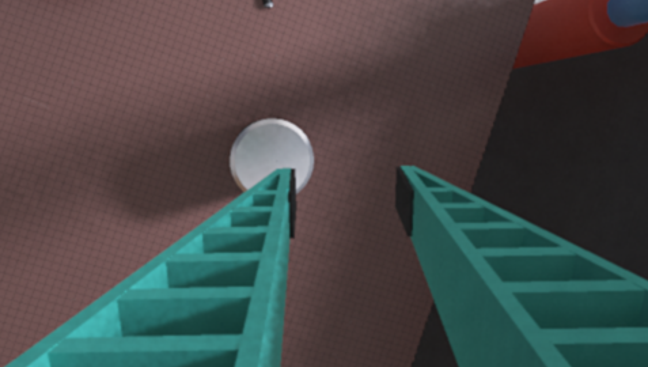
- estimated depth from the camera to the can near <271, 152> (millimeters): 405
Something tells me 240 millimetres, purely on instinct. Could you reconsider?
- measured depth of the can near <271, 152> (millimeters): 405
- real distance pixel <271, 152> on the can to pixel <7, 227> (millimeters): 299
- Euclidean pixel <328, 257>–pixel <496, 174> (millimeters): 515
